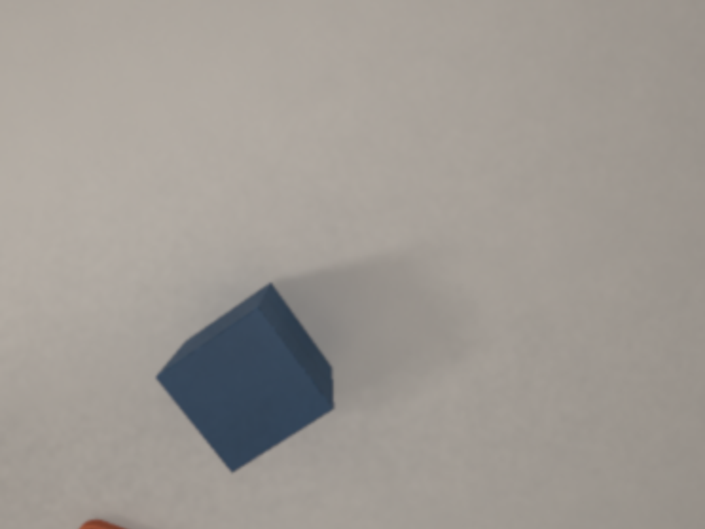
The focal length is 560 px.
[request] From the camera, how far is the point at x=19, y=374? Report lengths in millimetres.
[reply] 252 mm
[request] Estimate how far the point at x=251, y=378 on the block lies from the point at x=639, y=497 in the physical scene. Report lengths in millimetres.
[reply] 205 mm
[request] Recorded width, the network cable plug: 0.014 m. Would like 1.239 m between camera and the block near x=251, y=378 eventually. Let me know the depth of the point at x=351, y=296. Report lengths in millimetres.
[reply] 254 mm
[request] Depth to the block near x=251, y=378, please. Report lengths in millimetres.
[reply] 207 mm
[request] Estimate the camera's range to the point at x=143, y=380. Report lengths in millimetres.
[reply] 255 mm
